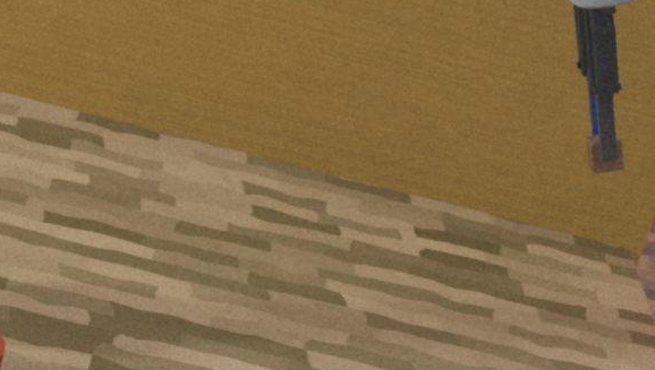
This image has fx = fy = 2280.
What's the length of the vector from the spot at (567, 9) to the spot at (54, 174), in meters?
About 0.49 meters
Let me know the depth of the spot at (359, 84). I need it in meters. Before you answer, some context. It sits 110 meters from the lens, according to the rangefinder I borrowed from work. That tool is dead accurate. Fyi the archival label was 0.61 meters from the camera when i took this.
I think there's been a mix-up: it looks like 2.12 meters, not 110 meters.
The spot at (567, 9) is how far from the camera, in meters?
About 2.09 meters
